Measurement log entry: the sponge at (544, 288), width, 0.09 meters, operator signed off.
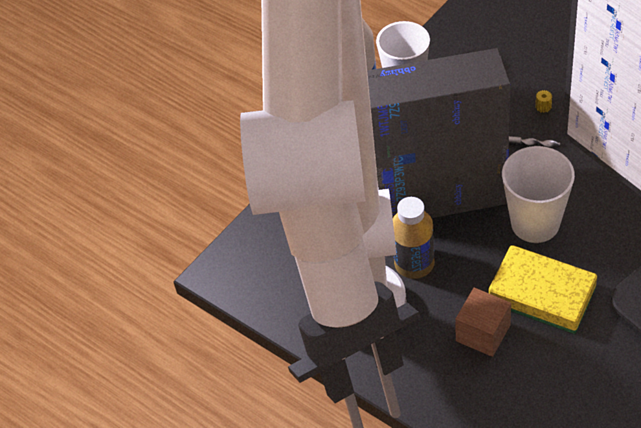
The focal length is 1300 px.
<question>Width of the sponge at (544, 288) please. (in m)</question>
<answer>0.09</answer>
